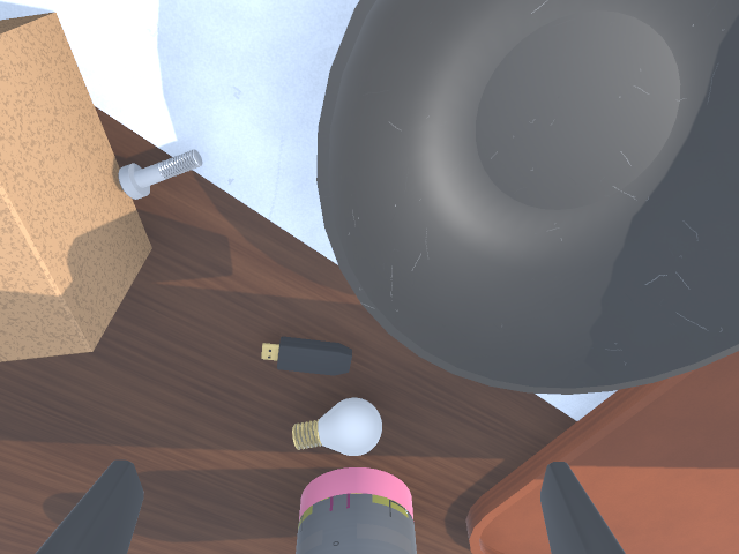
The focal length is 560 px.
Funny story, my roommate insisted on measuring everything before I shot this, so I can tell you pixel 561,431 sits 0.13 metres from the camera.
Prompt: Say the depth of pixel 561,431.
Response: 0.13 metres

